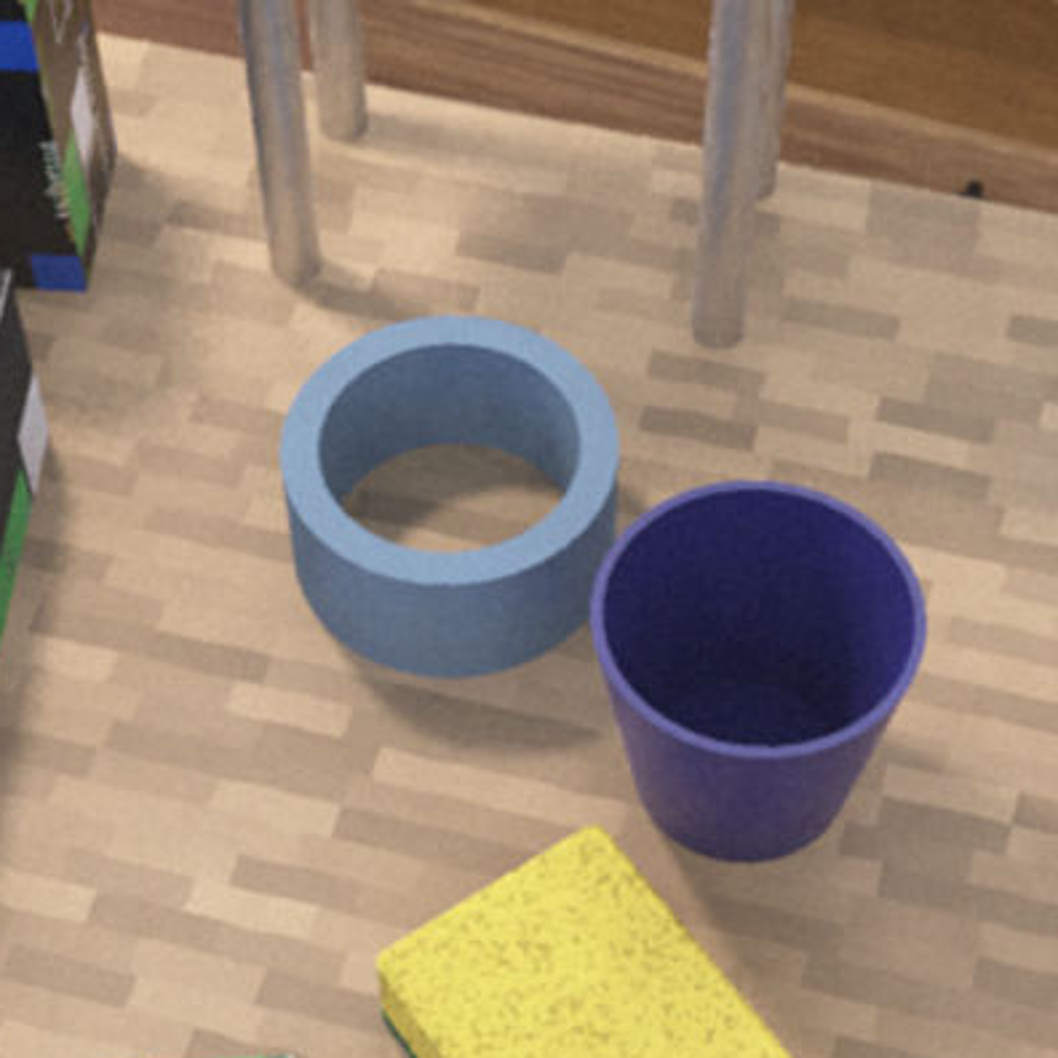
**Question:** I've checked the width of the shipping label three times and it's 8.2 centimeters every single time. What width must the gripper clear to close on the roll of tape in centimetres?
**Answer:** 9.3 centimeters

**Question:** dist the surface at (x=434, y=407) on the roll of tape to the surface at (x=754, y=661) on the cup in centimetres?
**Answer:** 12.9 centimeters

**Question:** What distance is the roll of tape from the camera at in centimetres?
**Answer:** 82.7 centimeters

